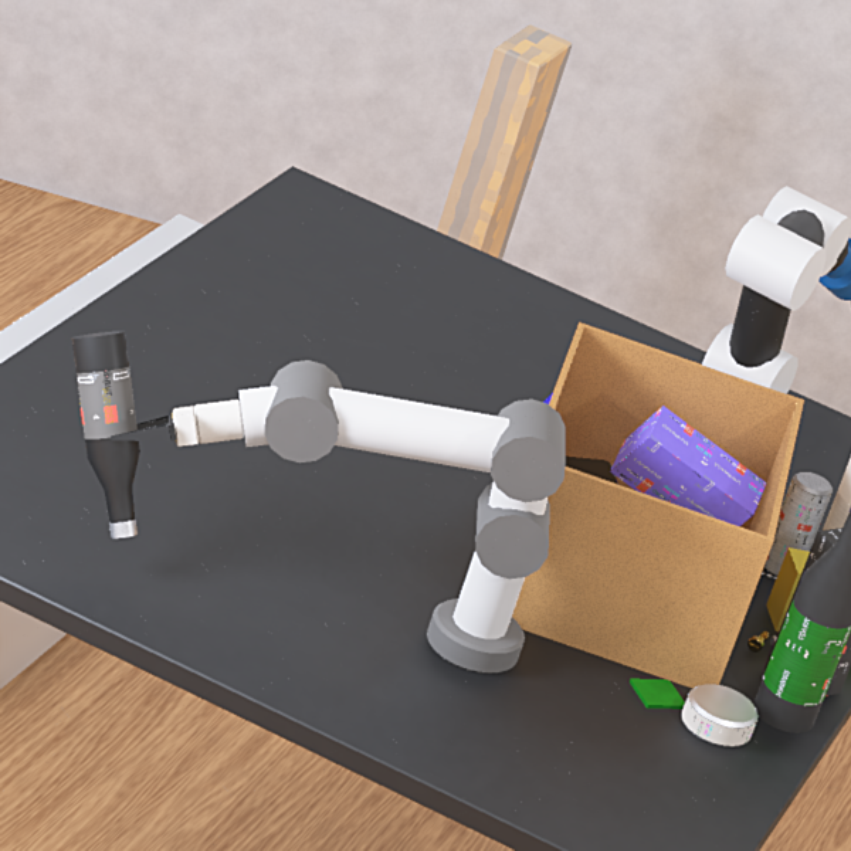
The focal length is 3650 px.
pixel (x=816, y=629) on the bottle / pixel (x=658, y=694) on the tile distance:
0.2 meters
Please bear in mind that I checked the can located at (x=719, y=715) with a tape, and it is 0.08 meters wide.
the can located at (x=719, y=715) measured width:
0.08 meters
